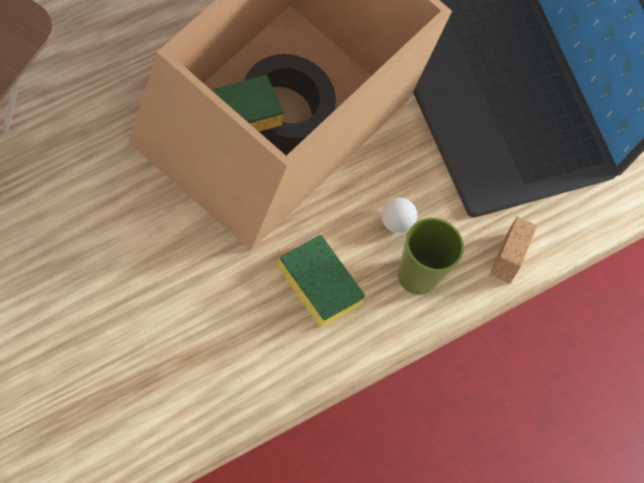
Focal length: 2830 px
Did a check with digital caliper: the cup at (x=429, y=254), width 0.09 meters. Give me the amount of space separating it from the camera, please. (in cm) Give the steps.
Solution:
Physical span ≈ 9.0 cm (given)
Opposite edges: (399, 281), (452, 226)
Span in pixels = √((452 - 399)² + (281 - 226)²) = 76 px
Distance from the camera = focal length · physical span / span in pixels = 2830 · 9.0 / 76 = 335.1 cm
